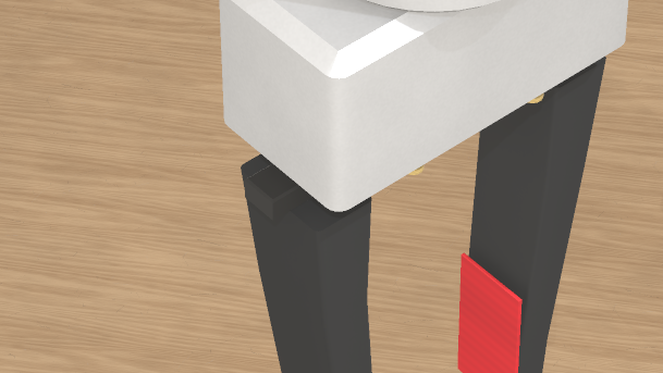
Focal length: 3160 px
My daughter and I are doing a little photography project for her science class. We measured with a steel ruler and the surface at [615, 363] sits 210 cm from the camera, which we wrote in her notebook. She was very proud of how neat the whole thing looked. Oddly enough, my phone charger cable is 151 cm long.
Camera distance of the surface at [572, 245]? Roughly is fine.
219 cm.
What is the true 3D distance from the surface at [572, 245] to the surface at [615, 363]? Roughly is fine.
12 cm.
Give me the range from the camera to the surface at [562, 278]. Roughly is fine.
217 cm.
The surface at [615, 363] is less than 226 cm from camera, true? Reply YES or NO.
YES.
